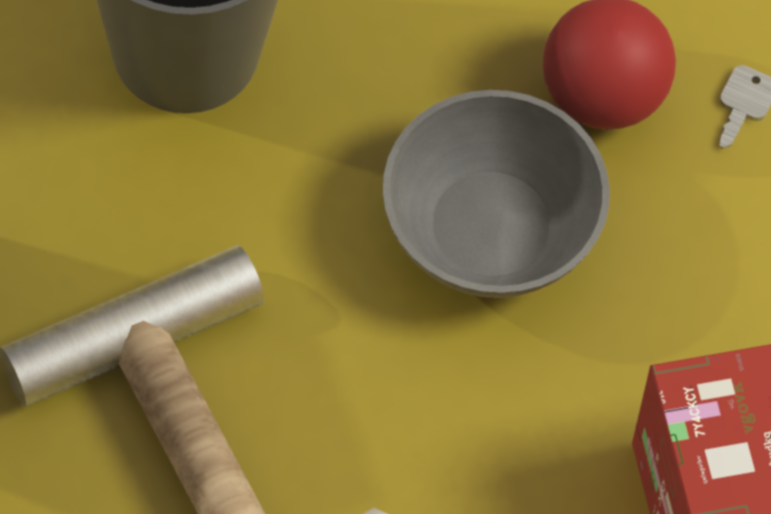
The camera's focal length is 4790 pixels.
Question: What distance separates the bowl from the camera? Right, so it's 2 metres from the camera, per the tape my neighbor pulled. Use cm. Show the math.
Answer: Depth ~ 200.0 cm (your figure)
There's nothing to calculate: the depth is 200.0 cm.
